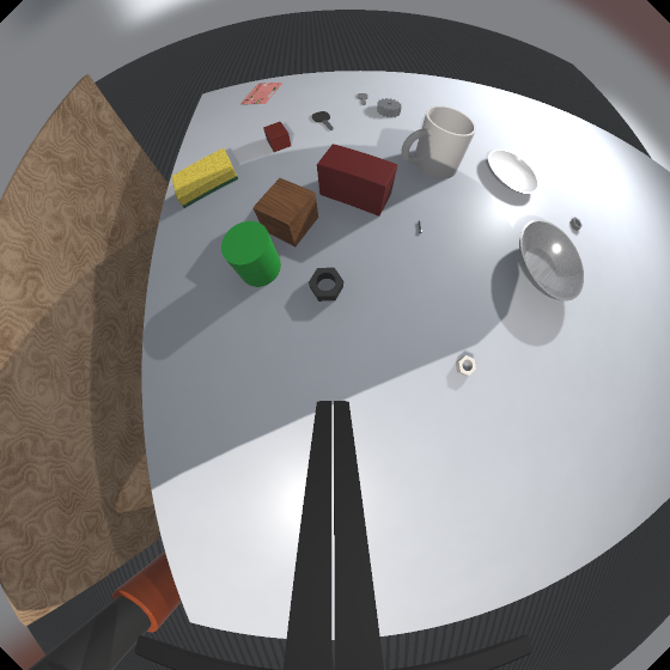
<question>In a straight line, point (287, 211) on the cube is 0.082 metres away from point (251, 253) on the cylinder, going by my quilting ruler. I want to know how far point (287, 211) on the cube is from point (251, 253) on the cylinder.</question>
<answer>0.082 metres</answer>
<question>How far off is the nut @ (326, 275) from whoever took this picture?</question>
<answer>around 0.396 metres</answer>
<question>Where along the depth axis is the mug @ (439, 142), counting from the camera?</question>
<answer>around 0.363 metres</answer>
